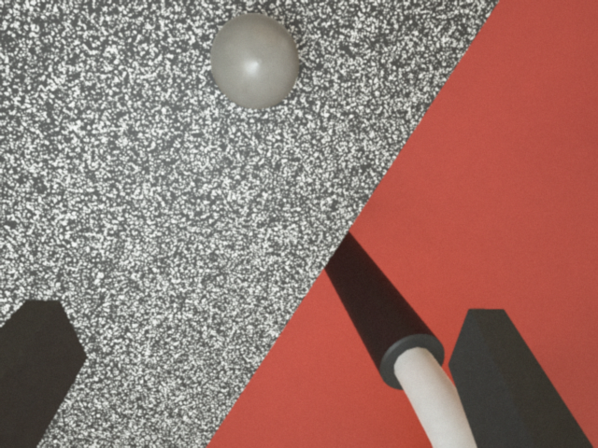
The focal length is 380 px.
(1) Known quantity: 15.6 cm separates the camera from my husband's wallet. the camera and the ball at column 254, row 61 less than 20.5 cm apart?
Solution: No.
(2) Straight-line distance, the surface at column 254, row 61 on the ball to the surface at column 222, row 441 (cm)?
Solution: 169.6 cm.
